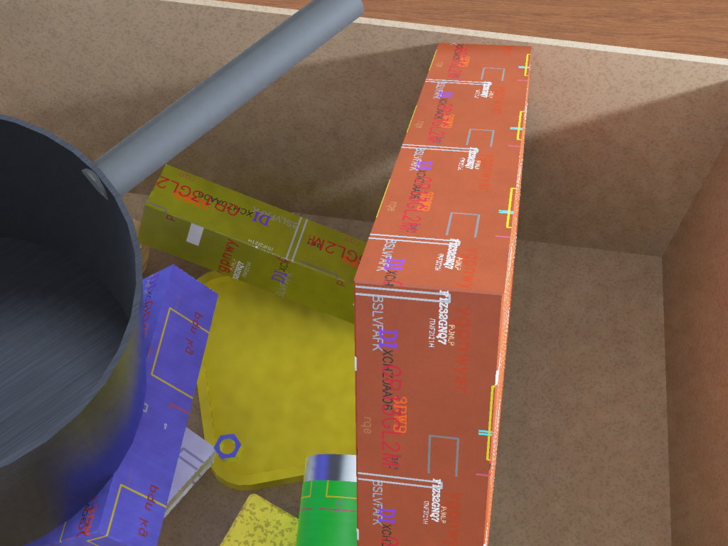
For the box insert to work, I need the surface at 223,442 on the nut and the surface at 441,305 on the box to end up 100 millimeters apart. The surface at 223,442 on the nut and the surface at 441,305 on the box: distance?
Roughly 333 millimeters.
